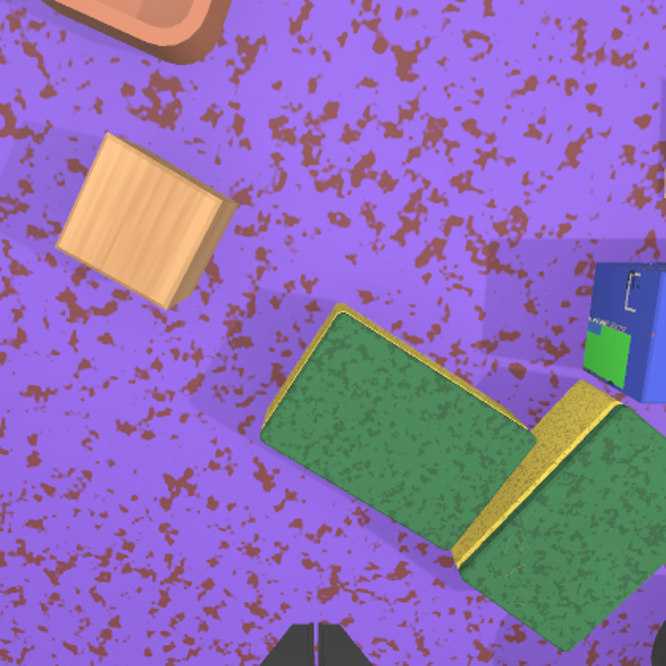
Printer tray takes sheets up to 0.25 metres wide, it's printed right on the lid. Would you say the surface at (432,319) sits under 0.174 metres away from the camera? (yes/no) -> No.
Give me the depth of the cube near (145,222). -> 0.189 metres.
